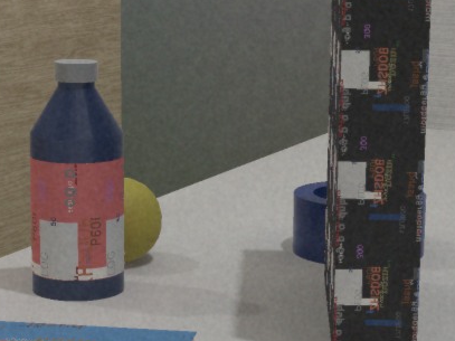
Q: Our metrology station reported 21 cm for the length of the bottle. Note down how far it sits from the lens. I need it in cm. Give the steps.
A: Physical size ≈ 21.0 cm (from the question)
Endpoints: (76, 59), (76, 301)
Size in pixels = 301 - 59 = 242 px
Focal length ≈ 1460 px
Depth = focal length · physical size / size in pixels = 1460 · 21.0 / 242 = 126.7 cm
